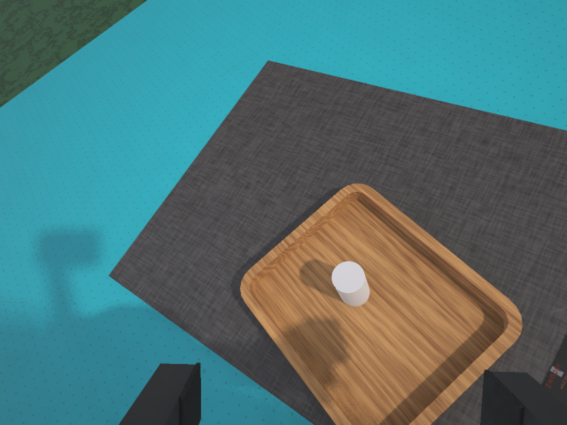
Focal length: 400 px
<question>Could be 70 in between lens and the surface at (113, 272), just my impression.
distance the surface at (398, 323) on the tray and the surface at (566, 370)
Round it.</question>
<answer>3 in</answer>
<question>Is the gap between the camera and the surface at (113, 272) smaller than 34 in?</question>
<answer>yes</answer>
